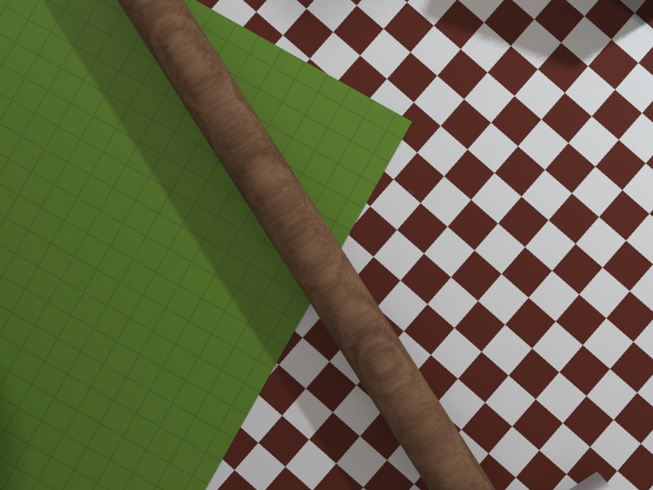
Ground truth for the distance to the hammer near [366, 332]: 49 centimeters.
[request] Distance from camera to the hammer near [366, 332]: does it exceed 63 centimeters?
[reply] No.
